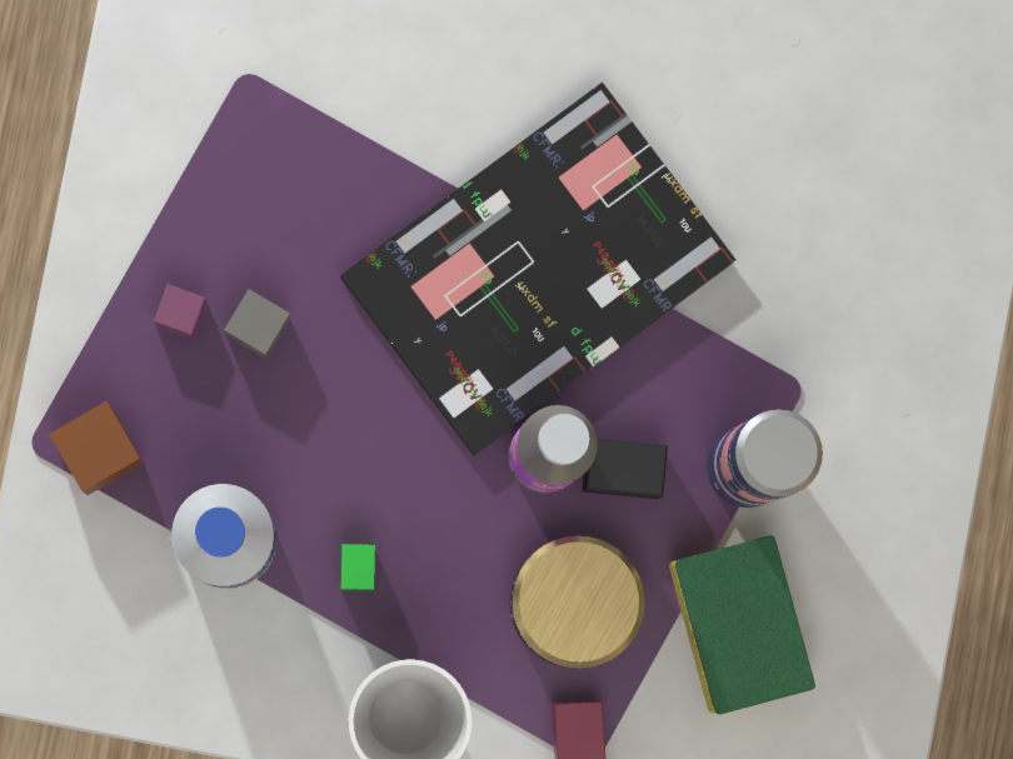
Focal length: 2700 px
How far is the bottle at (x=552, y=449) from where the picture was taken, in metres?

1.62 metres

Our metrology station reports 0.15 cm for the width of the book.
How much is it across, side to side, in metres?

0.15 cm can't be right. It looks like about 0.15 metres.

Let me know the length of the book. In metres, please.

0.21 metres

